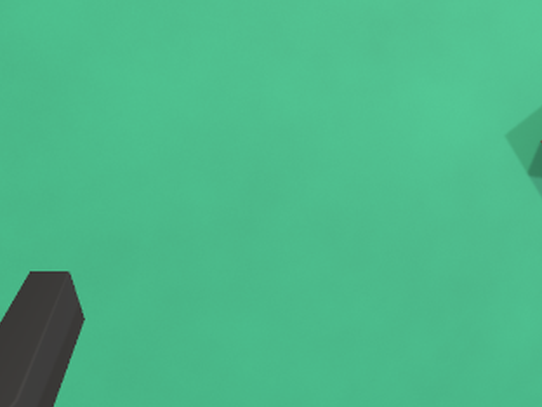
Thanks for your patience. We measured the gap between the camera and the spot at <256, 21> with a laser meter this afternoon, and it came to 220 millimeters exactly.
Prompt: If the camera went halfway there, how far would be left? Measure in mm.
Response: 110

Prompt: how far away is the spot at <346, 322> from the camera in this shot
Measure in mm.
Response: 256

